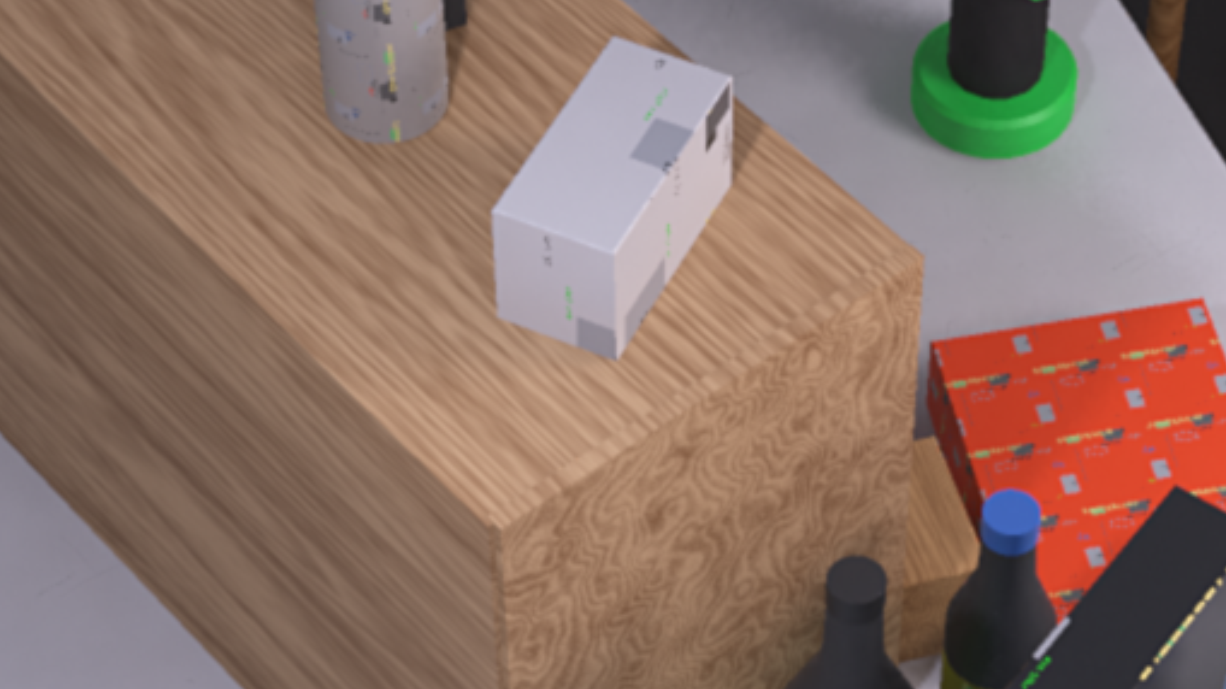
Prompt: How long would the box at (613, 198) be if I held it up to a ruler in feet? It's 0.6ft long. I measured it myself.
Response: 0.6

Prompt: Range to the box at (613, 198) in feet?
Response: 7.7

